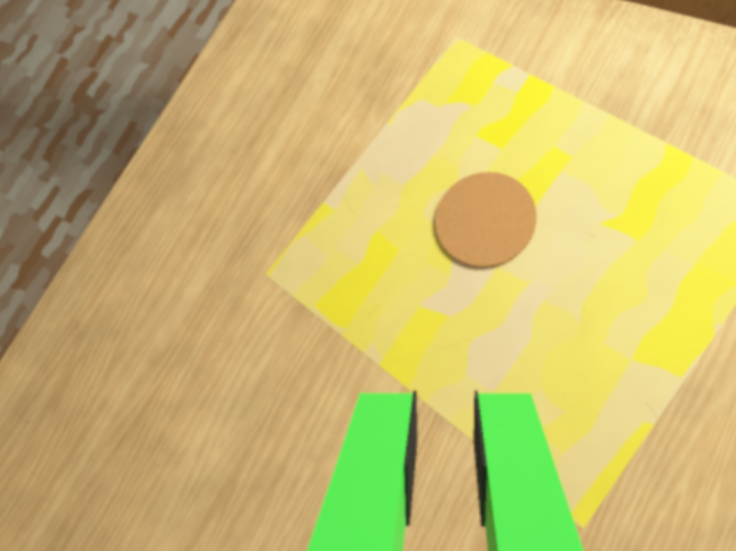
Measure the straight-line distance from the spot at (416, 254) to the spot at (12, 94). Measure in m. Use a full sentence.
Going straight from the spot at (416, 254) to the spot at (12, 94) covers 1.855 m.
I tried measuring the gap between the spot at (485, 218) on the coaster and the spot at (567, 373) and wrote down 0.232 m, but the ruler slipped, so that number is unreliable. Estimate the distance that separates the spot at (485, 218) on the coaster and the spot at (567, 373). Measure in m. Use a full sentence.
The segment joining the spot at (485, 218) on the coaster and the spot at (567, 373) has a length of 0.146 m.
